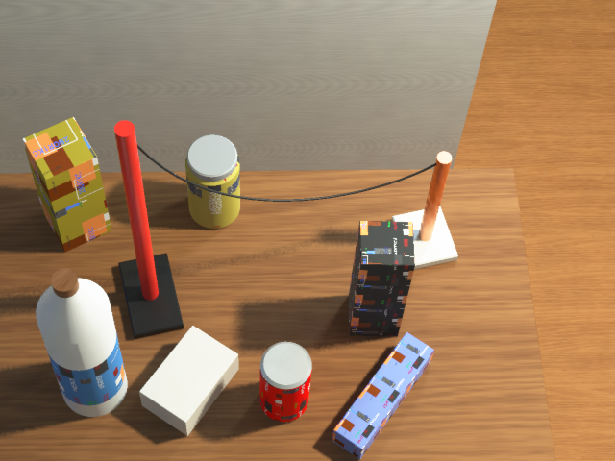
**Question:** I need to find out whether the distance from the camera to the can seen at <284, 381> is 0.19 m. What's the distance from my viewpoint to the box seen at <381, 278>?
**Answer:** About 1.56 m.

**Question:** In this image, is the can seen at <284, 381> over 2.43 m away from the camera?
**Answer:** No.

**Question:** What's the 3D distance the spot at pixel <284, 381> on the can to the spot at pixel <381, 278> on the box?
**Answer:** About 0.18 m.

